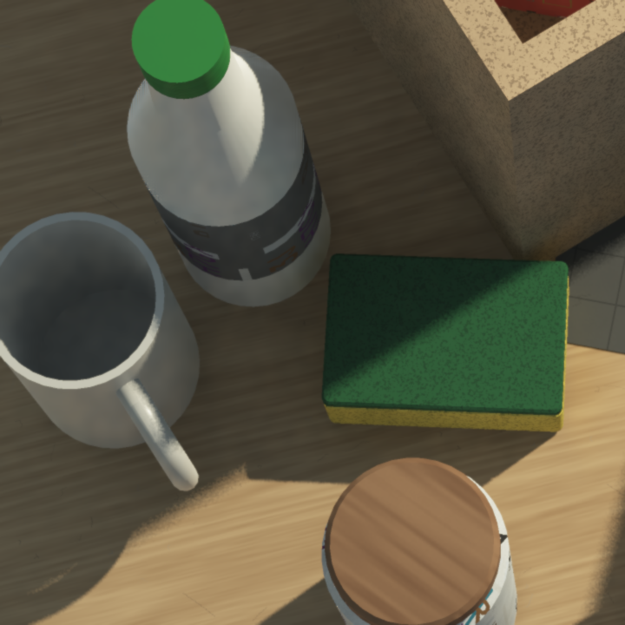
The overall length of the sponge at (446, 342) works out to 9 centimeters.
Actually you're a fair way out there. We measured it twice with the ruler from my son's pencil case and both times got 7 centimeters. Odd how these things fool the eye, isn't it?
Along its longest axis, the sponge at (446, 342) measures 7 centimeters.
